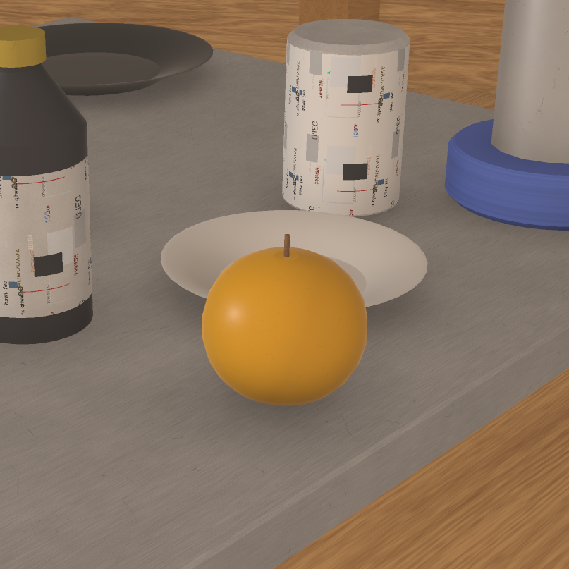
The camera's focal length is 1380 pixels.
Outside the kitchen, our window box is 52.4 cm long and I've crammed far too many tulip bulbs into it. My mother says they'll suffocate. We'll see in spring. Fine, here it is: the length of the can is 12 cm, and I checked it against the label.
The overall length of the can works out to 12 cm.
